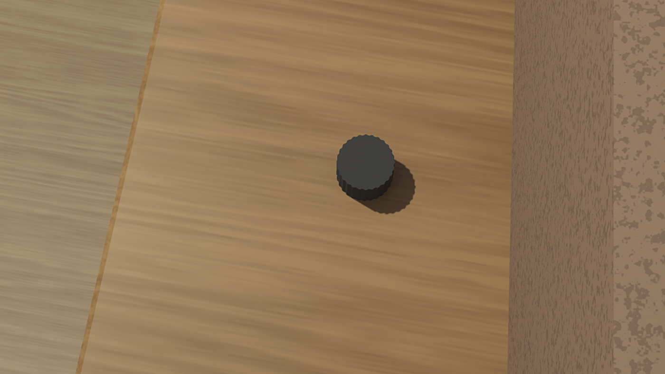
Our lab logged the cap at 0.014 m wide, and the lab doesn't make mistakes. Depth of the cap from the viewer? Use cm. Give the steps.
True size: about 1.4 cm, as given
Edges: (337, 165), (393, 170)
Apparent size = sqrt((393 - 337)^2 + (170 - 165)^2) = 56 px
Focal length: about 1500 px
Depth = focal length * true size / apparent size = 1500 * 1.4 / 56 = 37.5 cm
